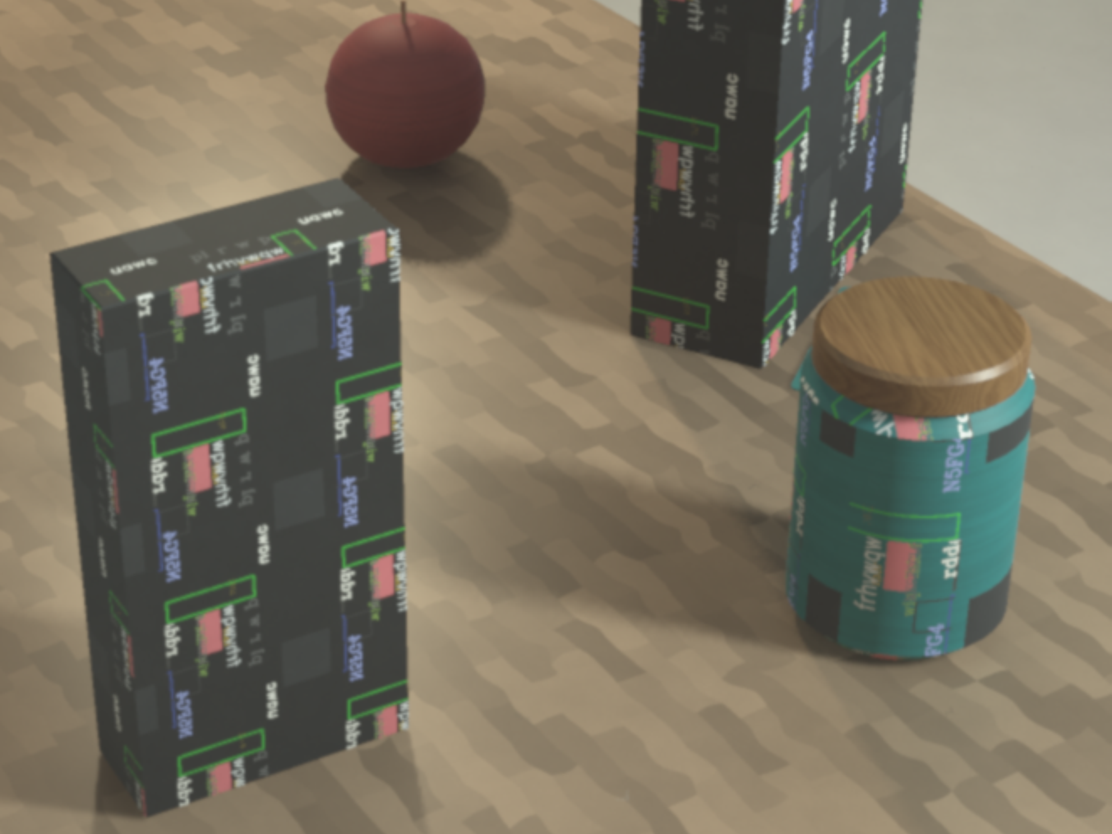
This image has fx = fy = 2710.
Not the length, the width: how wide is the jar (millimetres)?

Somewhere near 72 millimeters.

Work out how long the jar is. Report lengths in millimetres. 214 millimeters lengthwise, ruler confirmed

214 millimeters.

